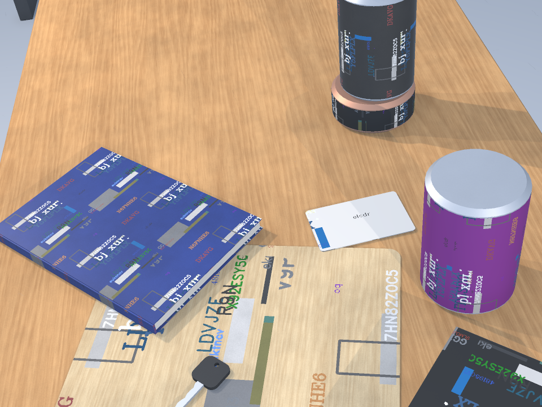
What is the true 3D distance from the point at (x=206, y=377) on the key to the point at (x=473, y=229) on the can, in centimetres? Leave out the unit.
22.2
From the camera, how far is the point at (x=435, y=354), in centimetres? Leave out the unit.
57
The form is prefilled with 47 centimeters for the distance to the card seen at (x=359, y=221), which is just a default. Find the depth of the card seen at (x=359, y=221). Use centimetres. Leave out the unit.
68
